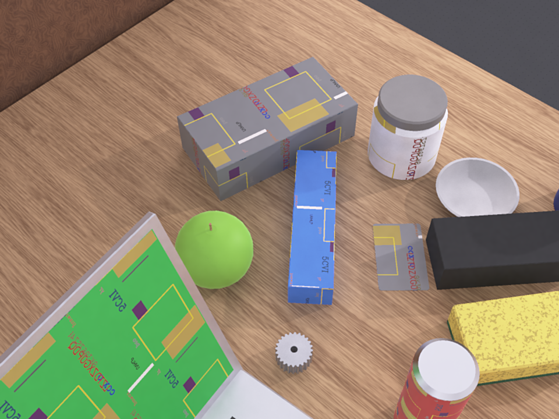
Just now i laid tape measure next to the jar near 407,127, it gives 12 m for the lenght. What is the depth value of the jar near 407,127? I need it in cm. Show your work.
12 m can't be right, so I'll go by the picture.
Actual size ≈ 12.0 cm
Endpoints: (392, 177), (420, 75)
Size in pixels = √((420 − 392)² + (177 − 75)²) = 106 px
Focal length ≈ 710 px
Distance from the camera = focal length × actual size ÷ size in pixels = 710 × 12.0 ÷ 106 = 80.4 cm
